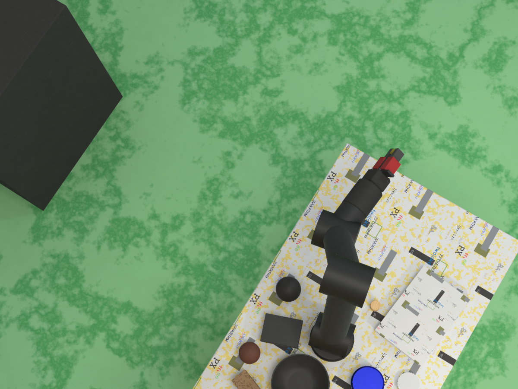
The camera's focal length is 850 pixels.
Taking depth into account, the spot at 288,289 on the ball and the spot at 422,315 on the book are 0.35 m apart.
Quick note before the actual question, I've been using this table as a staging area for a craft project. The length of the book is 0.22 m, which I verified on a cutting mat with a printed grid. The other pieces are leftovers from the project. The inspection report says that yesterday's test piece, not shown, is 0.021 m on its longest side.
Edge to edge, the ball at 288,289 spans 0.07 m.
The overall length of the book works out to 0.22 m.
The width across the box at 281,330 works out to 0.1 m.
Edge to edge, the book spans 0.15 m.
